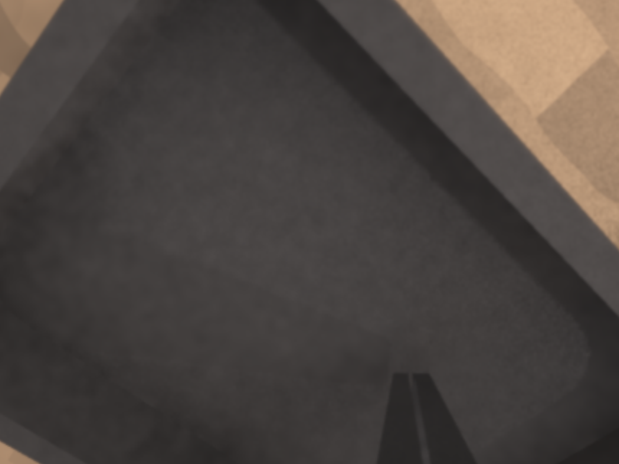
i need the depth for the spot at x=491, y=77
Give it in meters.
0.076 m
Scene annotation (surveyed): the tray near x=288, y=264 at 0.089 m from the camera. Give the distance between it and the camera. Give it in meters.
0.089 m
